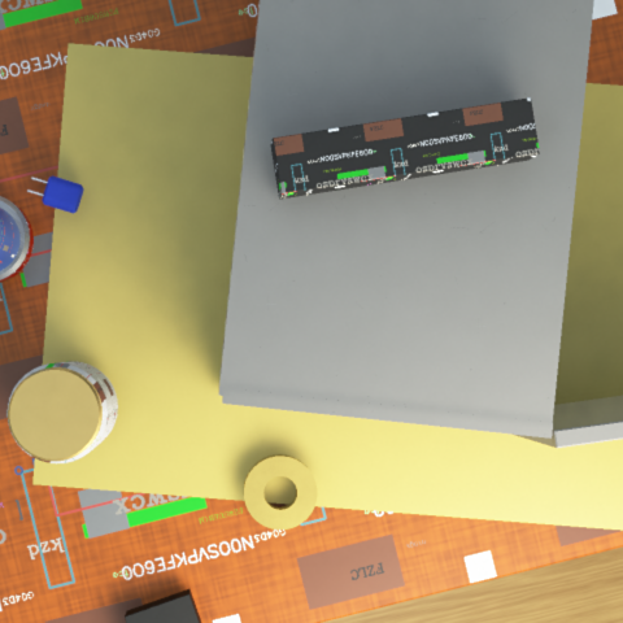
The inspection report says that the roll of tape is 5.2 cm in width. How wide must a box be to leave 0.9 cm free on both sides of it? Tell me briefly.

That would be 7 cm.

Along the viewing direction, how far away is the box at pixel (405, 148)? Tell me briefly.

The depth is 73.7 cm.

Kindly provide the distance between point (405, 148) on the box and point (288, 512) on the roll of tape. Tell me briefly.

I get 31.2 cm.

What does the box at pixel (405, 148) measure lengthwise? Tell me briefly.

15.3 cm end to end.

